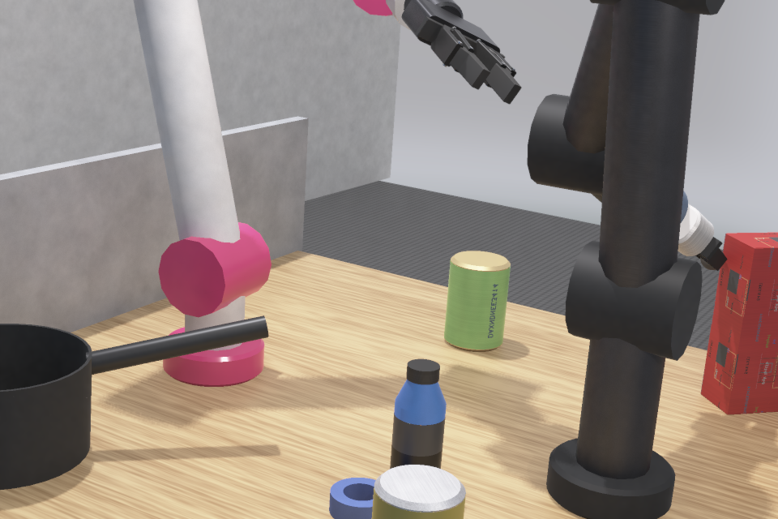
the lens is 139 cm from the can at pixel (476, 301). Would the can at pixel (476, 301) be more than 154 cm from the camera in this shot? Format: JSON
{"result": false}
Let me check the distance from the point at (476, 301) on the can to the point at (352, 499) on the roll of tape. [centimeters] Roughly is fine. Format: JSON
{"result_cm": 41}
